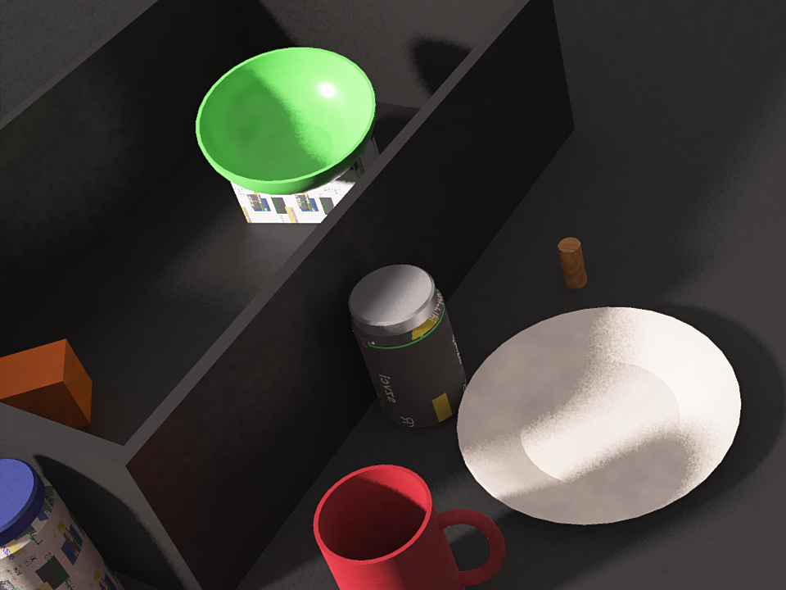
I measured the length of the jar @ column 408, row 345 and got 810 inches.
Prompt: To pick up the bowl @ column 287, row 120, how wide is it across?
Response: 6.3 inches.

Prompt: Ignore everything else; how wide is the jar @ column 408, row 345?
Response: 2.7 inches.

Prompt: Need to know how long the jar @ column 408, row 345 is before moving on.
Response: Roughly 5.2 inches. The 810 inches figure must have the wrong number or unit.

